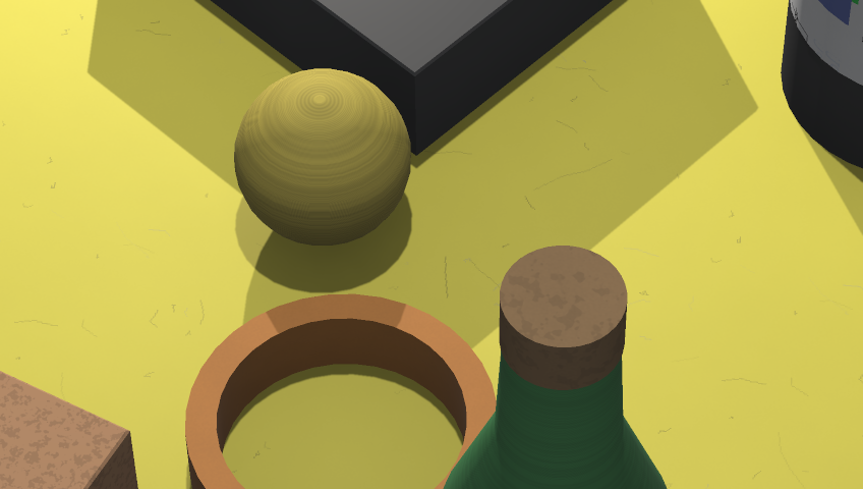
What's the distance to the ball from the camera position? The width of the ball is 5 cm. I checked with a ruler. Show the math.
True size = 5.0 cm, as given
Edge pixels: (234, 156), (410, 156)
Apparent size = 410 - 234 = 176 px
Focal length ≈ 3370 px
Depth = focal length × true size / apparent size = 3370 × 5.0 / 176 = 95.7 cm
